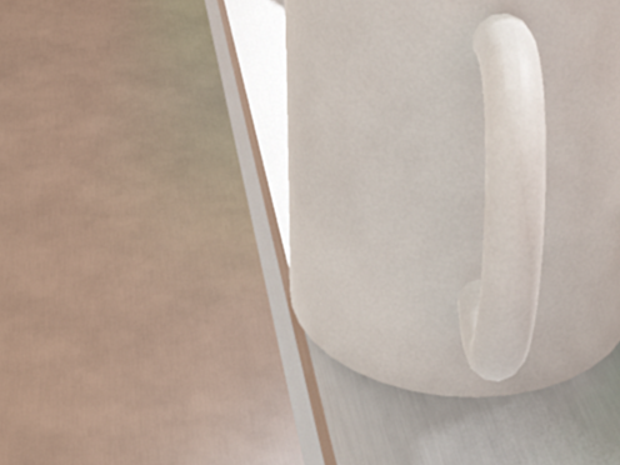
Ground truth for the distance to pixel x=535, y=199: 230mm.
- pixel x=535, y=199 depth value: 230mm
